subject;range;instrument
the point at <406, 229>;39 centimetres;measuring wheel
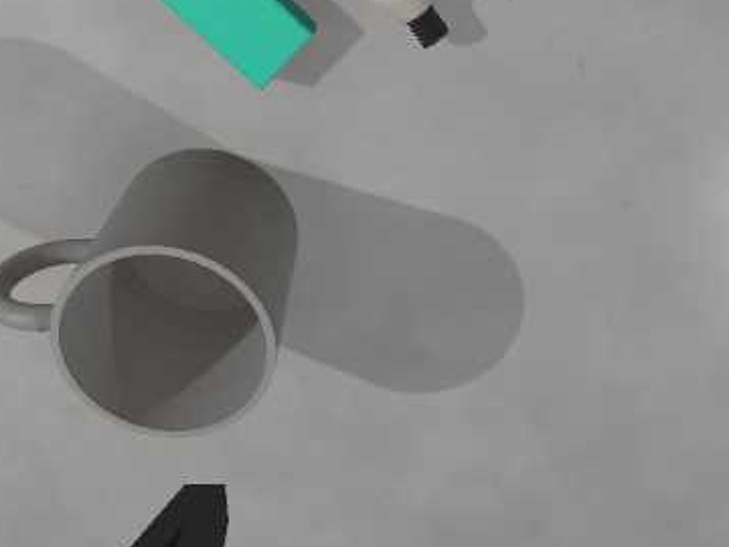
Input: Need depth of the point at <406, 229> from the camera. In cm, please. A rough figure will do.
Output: 39 centimetres.
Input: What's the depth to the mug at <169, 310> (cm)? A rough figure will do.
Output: Around 40 centimetres.
